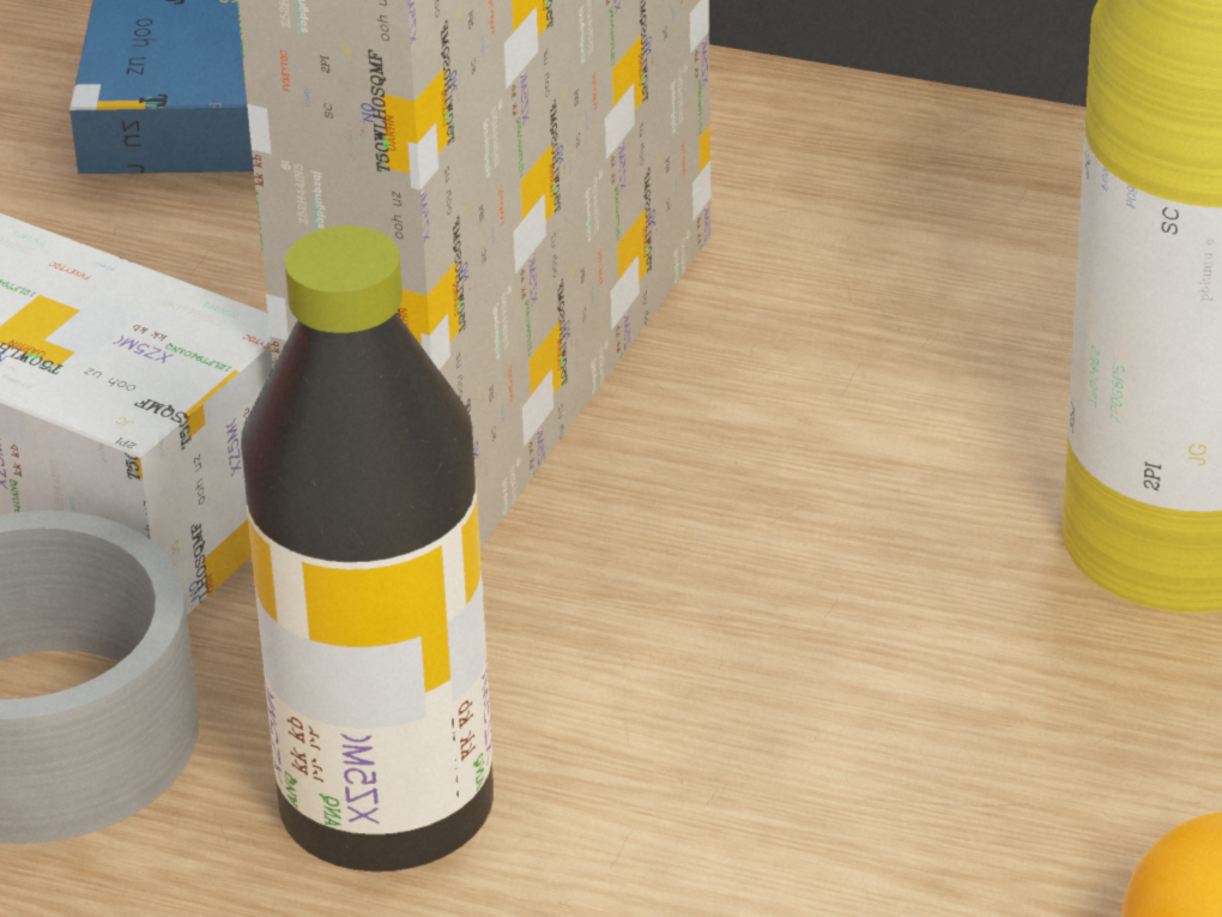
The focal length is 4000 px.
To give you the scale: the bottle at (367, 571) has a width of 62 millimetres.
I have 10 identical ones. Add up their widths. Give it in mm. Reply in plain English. It works out to 620 millimetres.
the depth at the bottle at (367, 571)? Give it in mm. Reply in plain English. Depth: 1075 millimetres.
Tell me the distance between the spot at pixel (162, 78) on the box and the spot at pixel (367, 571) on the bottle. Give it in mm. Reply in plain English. Straight line: 396 millimetres.
